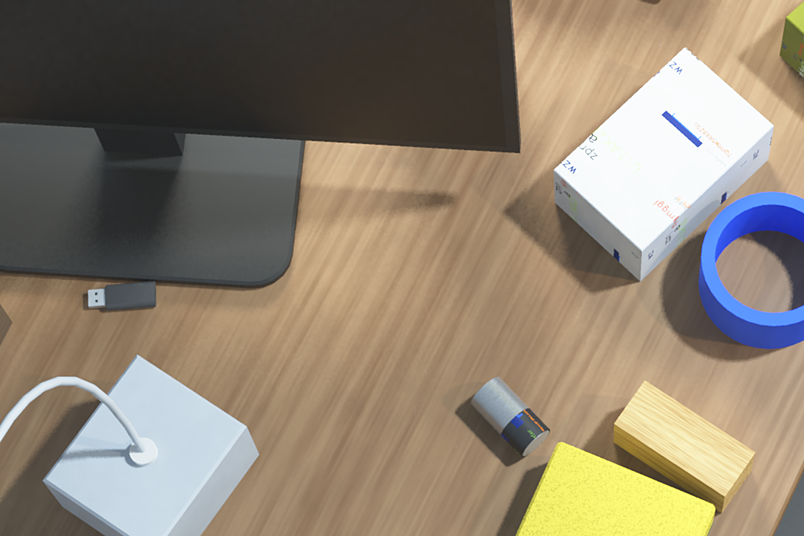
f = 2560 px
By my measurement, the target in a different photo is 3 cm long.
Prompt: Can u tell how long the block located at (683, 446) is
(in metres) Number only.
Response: 0.09

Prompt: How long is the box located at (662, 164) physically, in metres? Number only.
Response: 0.14

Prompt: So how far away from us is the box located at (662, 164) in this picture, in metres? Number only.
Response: 1.69

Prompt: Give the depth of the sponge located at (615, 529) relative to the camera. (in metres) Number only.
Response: 1.64

